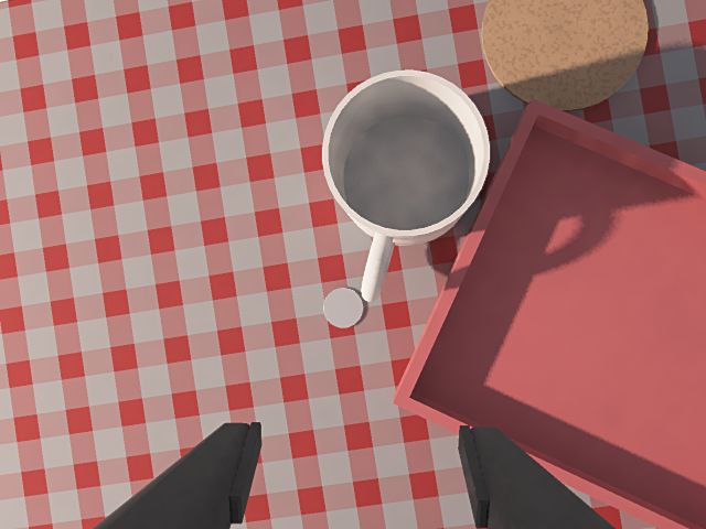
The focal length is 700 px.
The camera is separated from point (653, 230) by 42.7 cm.
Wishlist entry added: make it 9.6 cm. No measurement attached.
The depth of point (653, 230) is 42.7 cm.
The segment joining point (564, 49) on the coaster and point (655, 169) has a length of 9.3 cm.
